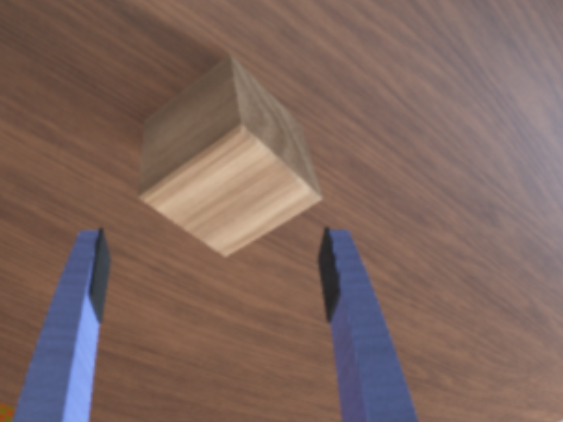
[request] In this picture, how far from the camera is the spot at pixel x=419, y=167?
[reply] Around 267 mm
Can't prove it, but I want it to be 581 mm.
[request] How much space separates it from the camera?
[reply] Around 267 mm
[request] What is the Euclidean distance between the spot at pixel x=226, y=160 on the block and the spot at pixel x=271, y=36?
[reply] Around 58 mm
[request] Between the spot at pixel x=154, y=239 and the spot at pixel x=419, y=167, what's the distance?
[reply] Around 146 mm
